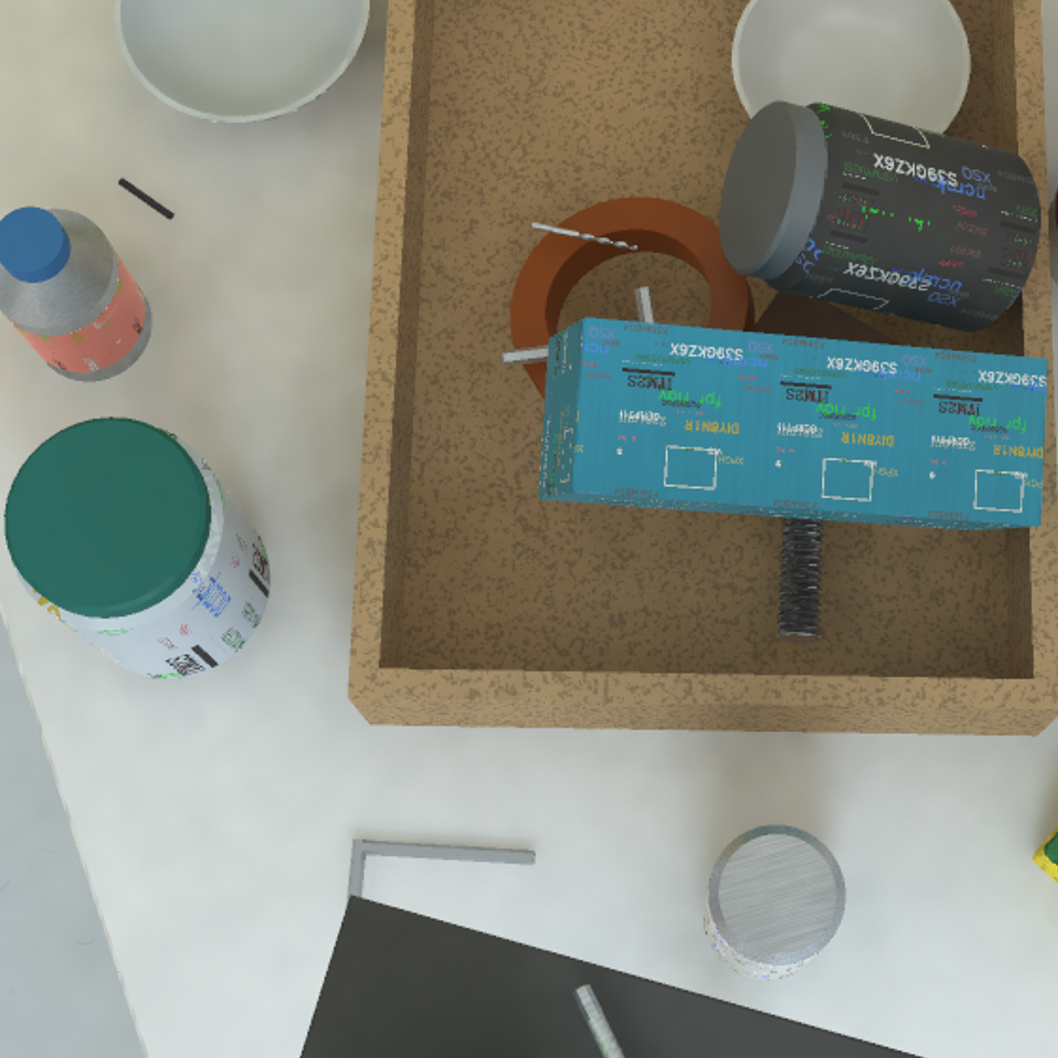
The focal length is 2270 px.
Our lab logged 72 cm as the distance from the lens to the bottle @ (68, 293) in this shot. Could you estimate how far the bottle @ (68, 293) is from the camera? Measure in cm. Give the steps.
Distance from the camera: about 72.0 cm (as stated)
So the depth is 72.0 cm.
